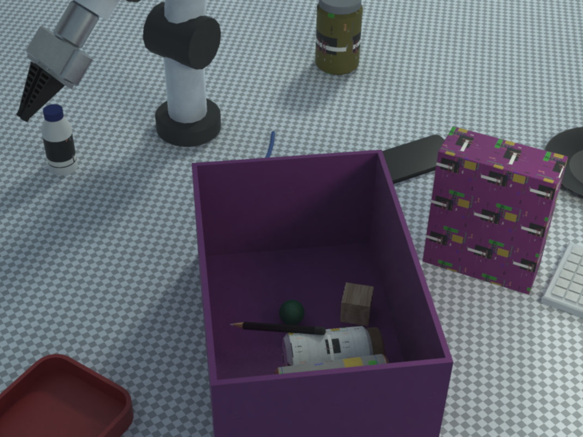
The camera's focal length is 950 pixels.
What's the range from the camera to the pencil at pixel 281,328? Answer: Approx. 117.8cm
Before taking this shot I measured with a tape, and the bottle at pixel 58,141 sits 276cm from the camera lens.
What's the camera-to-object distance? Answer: 276cm
